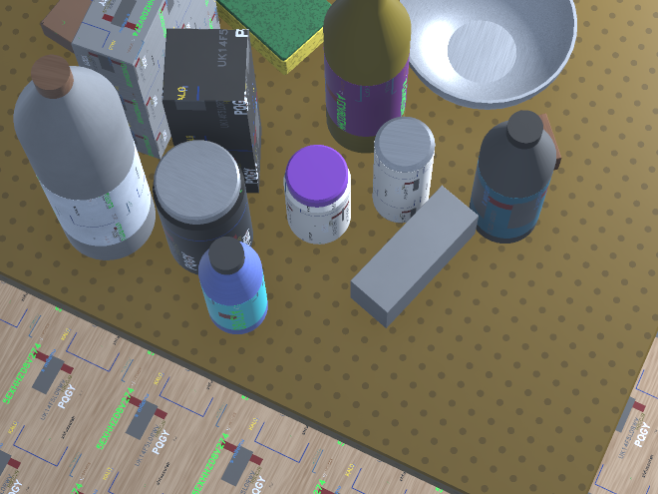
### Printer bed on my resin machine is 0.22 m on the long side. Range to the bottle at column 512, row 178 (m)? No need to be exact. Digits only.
1.3

